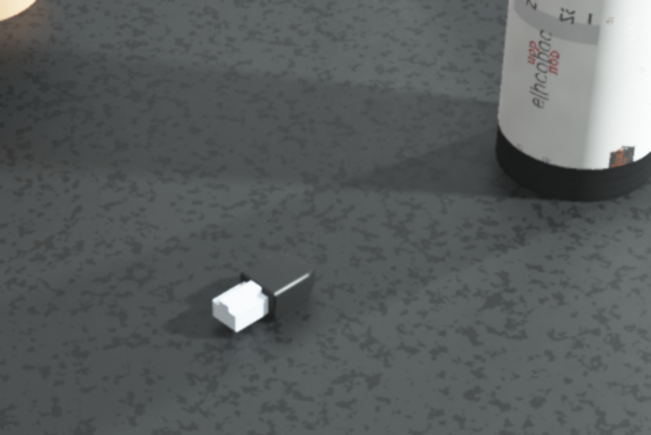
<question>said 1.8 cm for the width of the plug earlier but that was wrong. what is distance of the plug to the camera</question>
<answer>67.3 cm</answer>
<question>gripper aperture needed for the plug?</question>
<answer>2 cm</answer>
